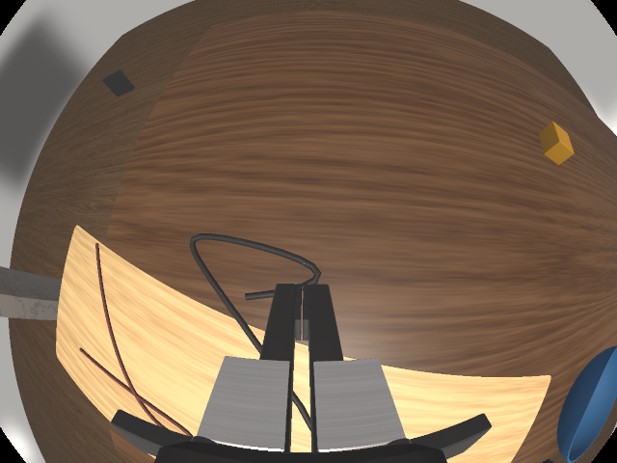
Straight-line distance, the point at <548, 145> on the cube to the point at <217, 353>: 422 mm.
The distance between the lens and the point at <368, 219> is 164 mm.
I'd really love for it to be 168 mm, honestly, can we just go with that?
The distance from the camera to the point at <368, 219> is 164 mm.
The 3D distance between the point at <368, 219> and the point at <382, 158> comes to 56 mm.
